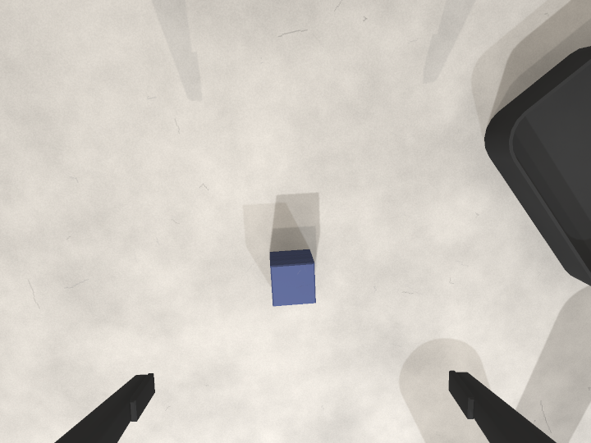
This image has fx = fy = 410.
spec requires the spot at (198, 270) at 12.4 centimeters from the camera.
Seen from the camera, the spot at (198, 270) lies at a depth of 26.1 centimeters.
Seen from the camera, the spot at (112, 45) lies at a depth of 22.4 centimeters.
